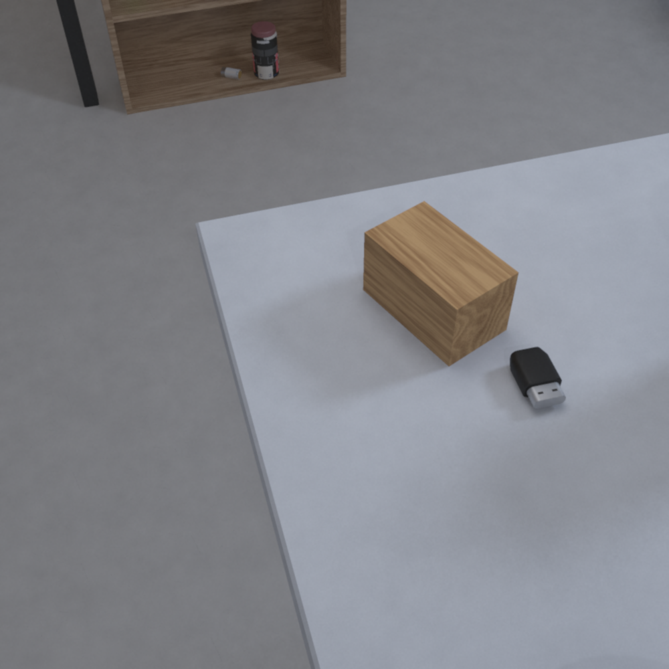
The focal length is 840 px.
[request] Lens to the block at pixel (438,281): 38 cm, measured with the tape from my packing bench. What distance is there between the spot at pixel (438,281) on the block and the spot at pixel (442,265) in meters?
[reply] 0.011
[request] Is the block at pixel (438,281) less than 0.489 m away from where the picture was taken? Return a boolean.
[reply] true
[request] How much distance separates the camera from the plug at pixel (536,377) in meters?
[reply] 0.379
